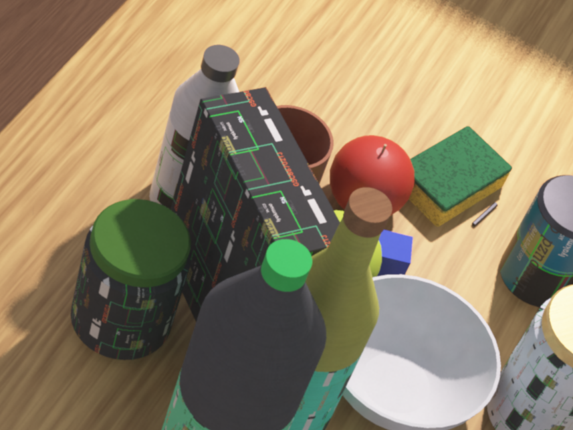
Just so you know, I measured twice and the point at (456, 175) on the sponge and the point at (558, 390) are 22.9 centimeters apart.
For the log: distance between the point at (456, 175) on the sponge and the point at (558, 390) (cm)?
22.9 cm
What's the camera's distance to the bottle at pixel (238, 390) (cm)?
~82.2 cm
